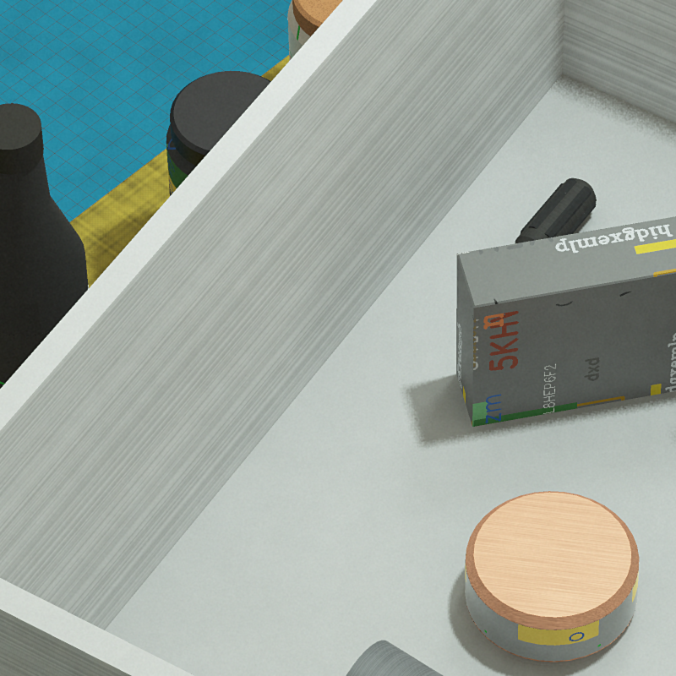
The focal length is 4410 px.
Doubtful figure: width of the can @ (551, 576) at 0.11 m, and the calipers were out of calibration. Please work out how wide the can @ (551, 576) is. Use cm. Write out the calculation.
Distance ≈ 214.7 cm
Endpoints: (465, 571), (637, 581)
Span in pixels = sqrt((637 - 465)^2 + (581 - 571)^2) = 172 px
True span = distance * span in pixels / focal length = 214.7 * 172 / 4410 = 8.4 cm
